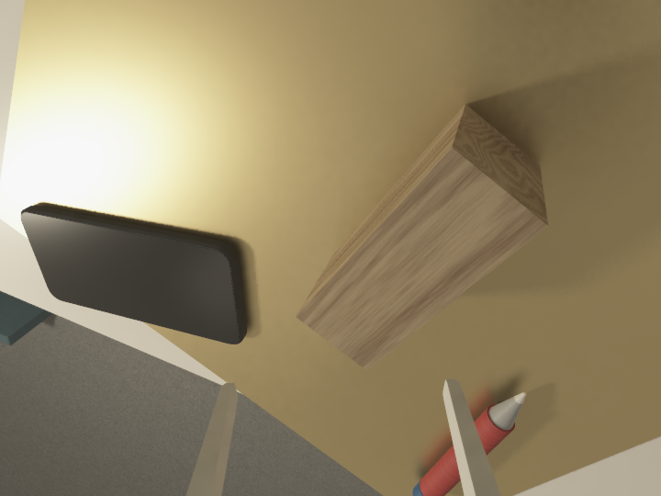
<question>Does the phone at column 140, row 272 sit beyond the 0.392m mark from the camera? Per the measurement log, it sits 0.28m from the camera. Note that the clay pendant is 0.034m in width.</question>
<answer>No.</answer>
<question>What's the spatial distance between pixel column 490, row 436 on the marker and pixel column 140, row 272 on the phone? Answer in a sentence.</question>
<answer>I get 0.221m.</answer>
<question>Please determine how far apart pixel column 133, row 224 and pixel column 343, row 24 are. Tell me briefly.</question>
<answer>0.167m</answer>
